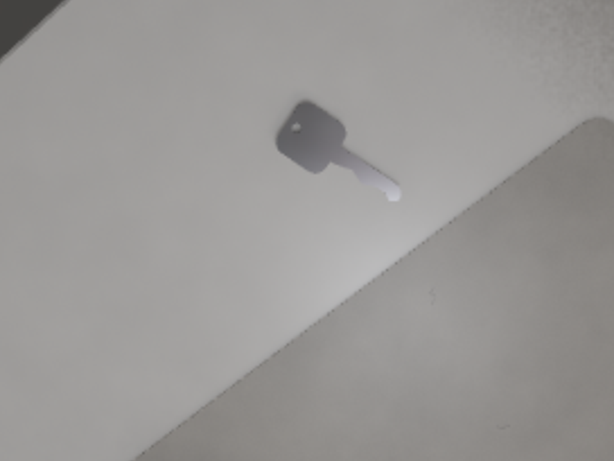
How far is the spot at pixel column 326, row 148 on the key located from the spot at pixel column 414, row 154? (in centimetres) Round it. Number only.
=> 4
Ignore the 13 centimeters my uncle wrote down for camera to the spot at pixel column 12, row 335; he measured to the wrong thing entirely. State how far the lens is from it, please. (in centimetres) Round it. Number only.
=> 44
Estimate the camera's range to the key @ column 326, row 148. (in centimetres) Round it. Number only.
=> 43
